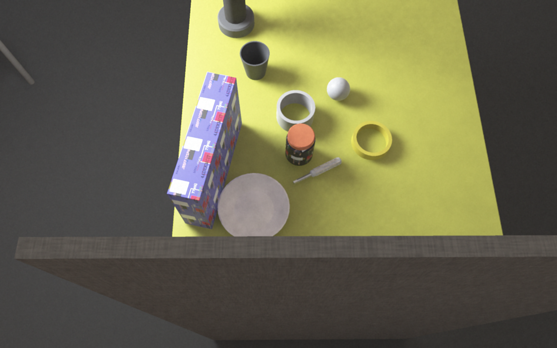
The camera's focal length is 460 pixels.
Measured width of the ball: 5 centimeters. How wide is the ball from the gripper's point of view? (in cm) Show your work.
Actual span = 5.0 cm (given)
No estimate is needed, so the answer is 5.0 cm.
